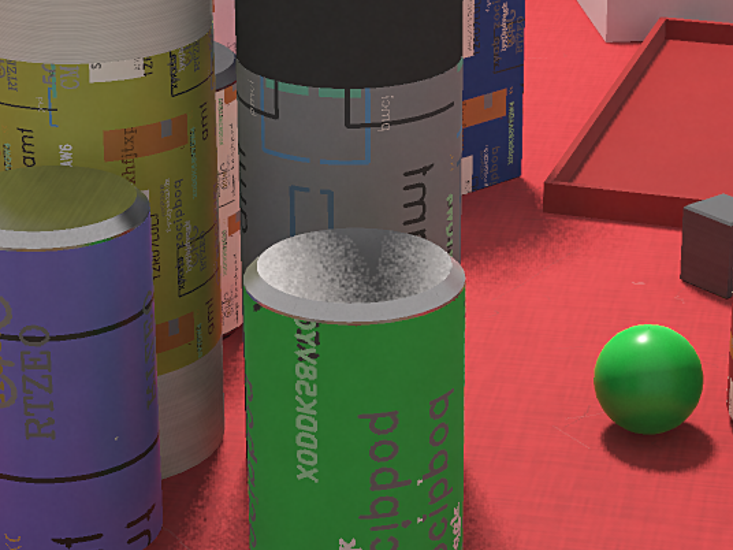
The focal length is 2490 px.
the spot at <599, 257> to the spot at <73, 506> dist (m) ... 0.336
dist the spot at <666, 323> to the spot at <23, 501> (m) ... 0.309
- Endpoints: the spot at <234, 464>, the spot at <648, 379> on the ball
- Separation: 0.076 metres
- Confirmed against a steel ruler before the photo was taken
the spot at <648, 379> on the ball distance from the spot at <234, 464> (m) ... 0.076
